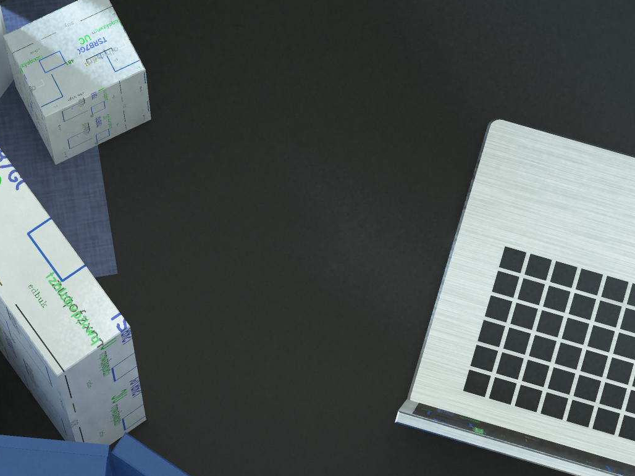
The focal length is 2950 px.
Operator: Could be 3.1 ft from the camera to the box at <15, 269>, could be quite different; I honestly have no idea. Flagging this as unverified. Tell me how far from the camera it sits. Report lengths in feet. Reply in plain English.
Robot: Estimated at 6 ft.
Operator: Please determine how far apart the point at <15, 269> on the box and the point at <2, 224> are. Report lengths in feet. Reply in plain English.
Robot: Close to 0.1 ft.
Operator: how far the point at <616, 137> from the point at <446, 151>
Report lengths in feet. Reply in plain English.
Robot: 0.4 ft
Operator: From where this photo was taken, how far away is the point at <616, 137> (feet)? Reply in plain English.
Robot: Close to 7.1 ft.
